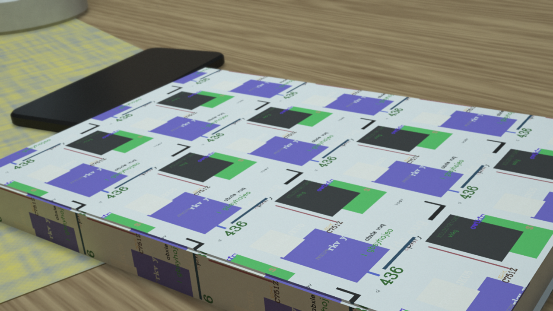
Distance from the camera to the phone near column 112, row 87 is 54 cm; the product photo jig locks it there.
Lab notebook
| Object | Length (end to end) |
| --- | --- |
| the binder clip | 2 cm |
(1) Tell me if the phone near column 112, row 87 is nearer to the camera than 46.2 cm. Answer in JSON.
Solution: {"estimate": false}
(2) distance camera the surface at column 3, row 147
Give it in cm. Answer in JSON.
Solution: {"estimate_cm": 47.2}
